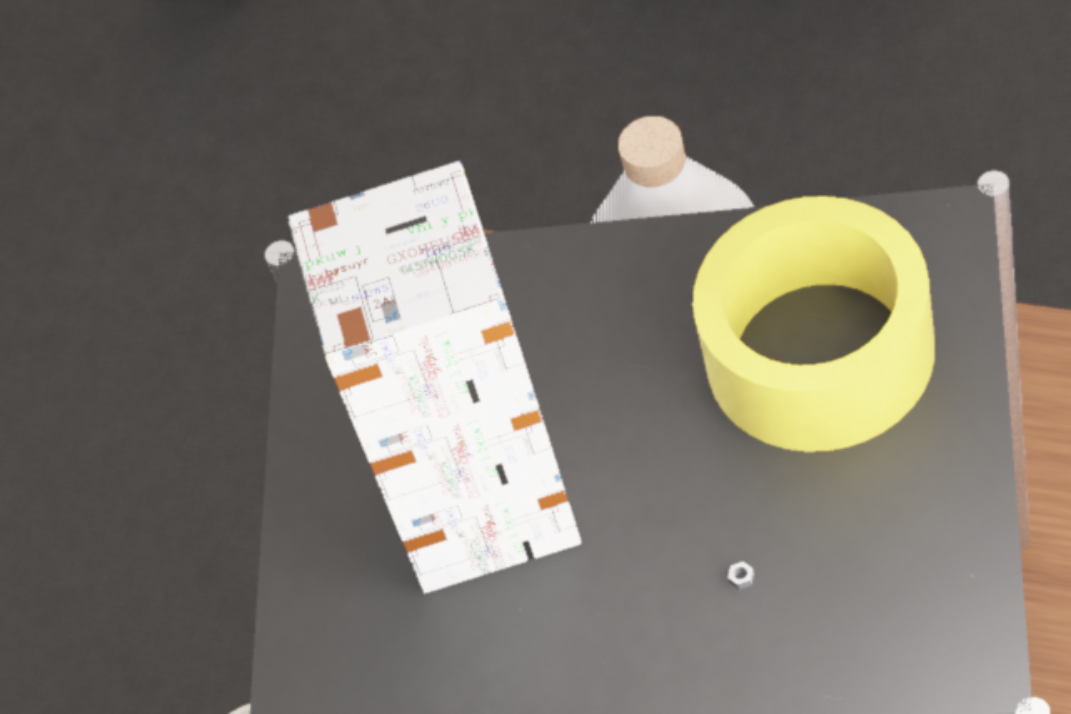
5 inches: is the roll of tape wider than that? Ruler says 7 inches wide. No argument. yep
